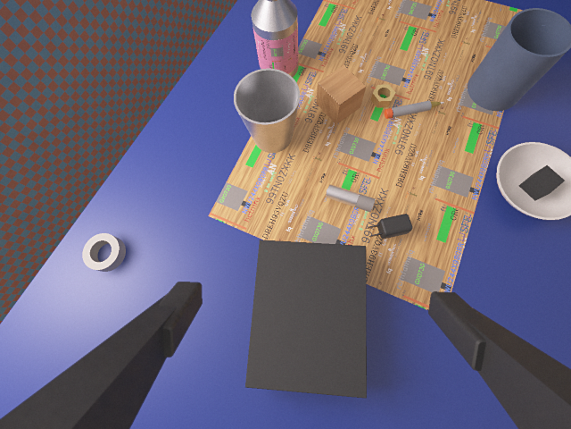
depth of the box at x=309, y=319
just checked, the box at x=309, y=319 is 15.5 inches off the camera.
15.5 inches
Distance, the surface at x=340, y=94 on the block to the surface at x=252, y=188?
7.7 inches
